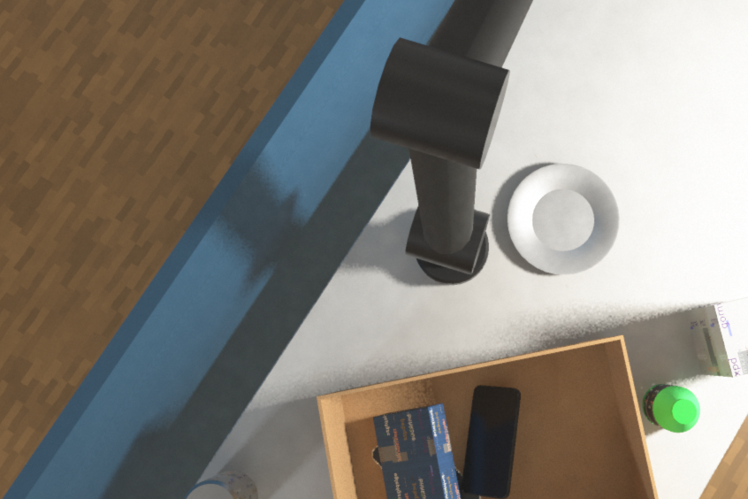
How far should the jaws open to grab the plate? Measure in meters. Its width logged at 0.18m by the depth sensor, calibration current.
0.18

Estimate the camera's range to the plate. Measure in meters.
1.6

